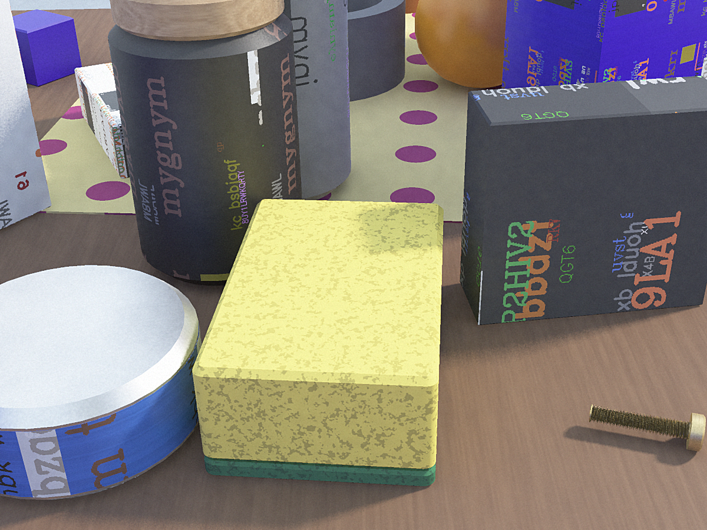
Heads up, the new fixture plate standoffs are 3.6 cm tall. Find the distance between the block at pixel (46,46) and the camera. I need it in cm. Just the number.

57.7

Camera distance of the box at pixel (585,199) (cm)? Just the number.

33.1

